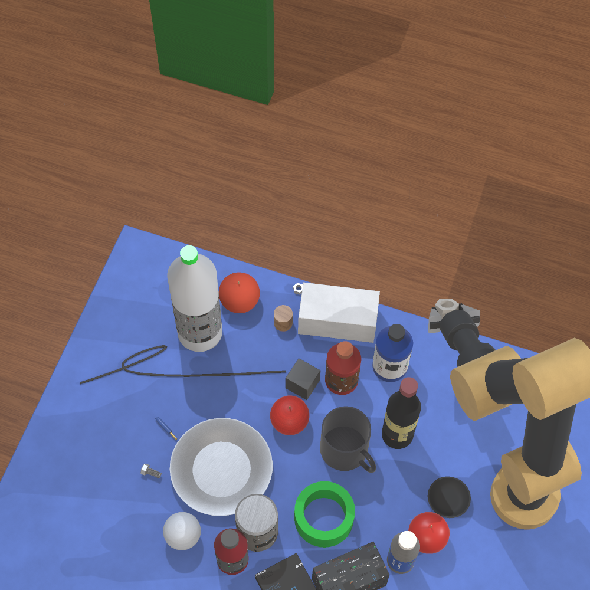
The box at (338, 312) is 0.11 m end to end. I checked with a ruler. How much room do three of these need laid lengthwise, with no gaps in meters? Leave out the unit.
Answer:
0.33
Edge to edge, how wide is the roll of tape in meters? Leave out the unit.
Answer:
0.08
